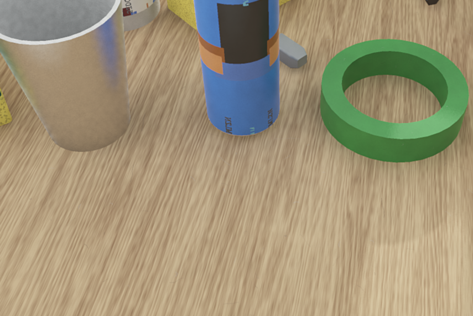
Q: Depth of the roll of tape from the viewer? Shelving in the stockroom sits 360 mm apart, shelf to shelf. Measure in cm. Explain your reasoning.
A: Physical size ~ 10.1 cm
Edge pixels: (320, 91), (465, 109)
Apparent size = sqrt((465 - 320)**2 + (109 - 91)**2) = 146 px
Focal length ~ 660 px
Distance = focal length * physical size / apparent size = 660 * 10.1 / 146 = 45.7 cm
